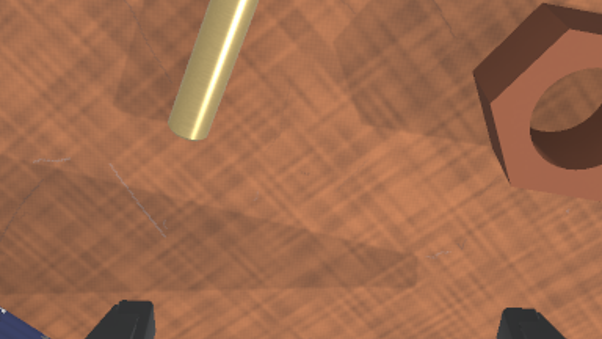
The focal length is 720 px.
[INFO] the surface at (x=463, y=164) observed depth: 16 centimeters
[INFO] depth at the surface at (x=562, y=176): 14 centimeters
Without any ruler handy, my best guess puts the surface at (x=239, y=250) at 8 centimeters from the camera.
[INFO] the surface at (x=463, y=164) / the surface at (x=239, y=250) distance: 6 centimeters
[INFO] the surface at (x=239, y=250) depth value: 17 centimeters
